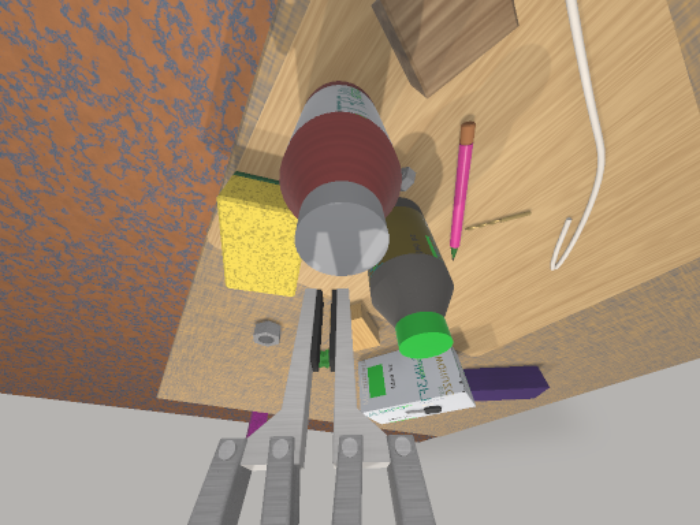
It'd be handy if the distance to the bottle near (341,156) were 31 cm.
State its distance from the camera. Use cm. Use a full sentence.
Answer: Along the camera's viewing axis, the bottle near (341,156) is 8 cm out.
